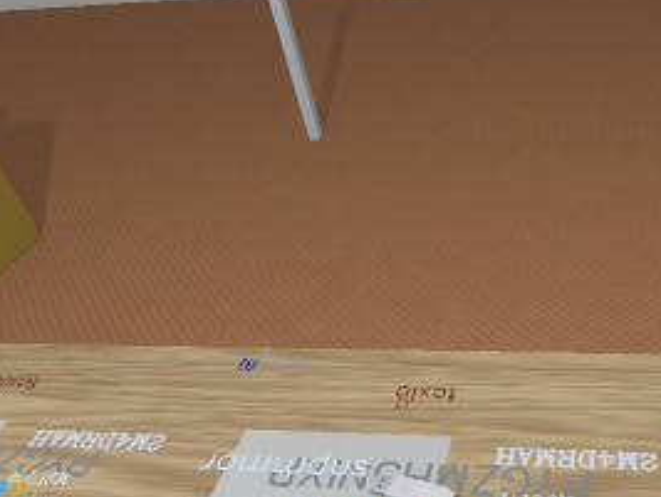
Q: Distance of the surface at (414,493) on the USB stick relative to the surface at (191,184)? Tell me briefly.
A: About 2293mm apart.
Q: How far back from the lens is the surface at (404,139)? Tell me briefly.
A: 2543mm from the camera.
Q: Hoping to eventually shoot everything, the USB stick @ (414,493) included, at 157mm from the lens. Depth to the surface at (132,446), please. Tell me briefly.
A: The surface at (132,446) sits about 489mm away.
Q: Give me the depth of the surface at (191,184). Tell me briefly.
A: About 2591mm.
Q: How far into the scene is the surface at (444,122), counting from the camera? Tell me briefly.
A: Somewhere near 2601mm.
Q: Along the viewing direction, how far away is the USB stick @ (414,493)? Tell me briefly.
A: It's about 379mm away.
